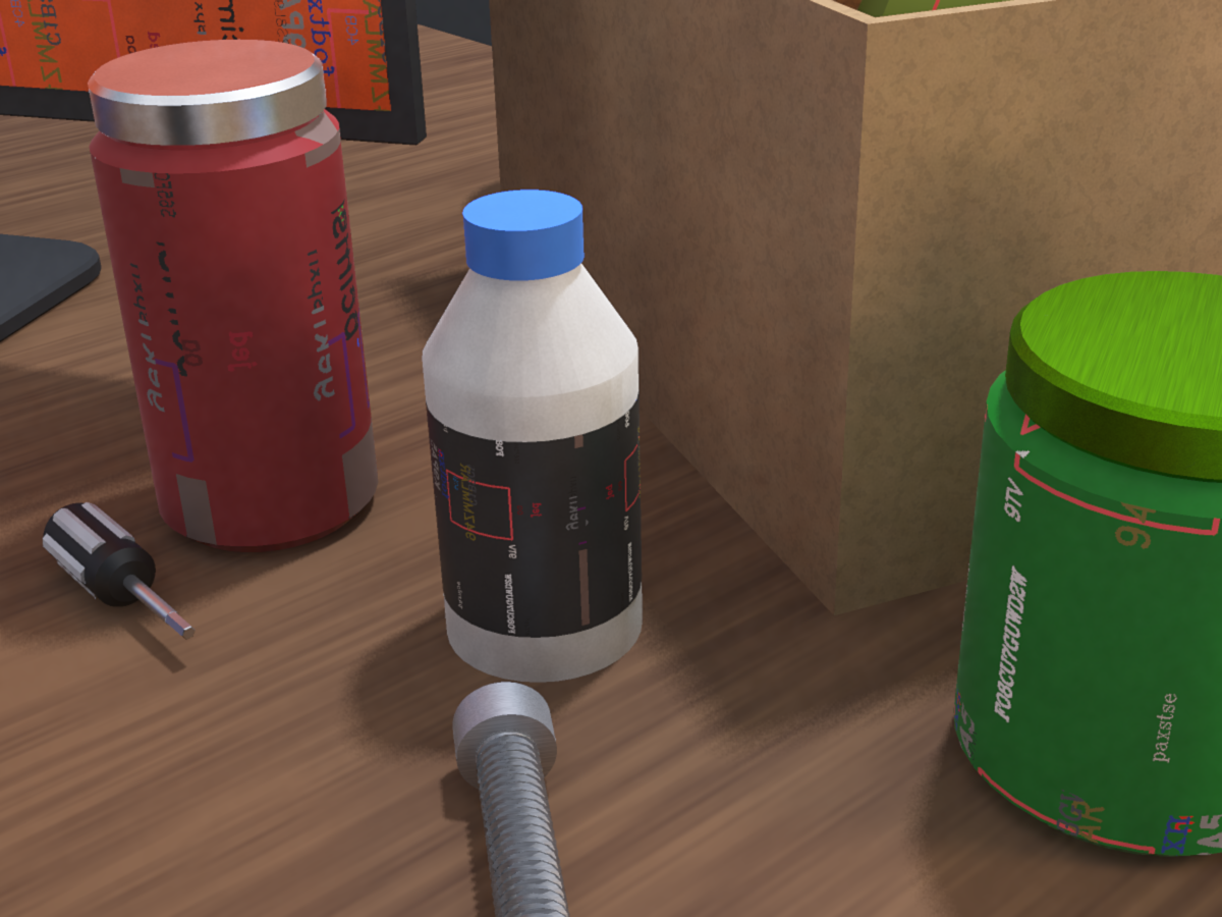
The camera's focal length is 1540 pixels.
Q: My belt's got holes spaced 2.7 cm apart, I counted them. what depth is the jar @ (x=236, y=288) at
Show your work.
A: True size ≈ 6.9 cm
Endpoints: (120, 308), (356, 282)
Size in the image = √((356 − 120)² + (308 − 282)²) = 237 px
Depth = focal length × true size ÷ size in the image = 1540 × 6.9 ÷ 237 = 44.8 cm
